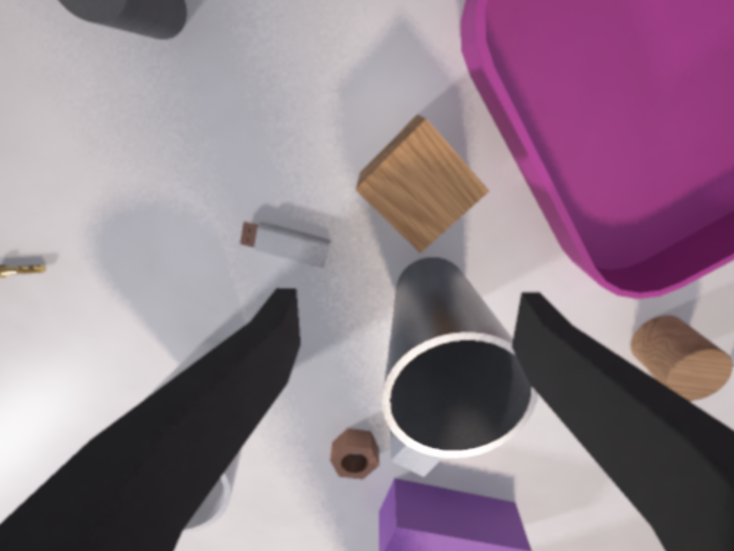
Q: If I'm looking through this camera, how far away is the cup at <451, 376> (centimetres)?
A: 21.3 centimetres
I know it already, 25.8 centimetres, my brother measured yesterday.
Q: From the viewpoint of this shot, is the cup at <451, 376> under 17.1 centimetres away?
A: No
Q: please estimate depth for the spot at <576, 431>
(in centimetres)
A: 11.1 centimetres
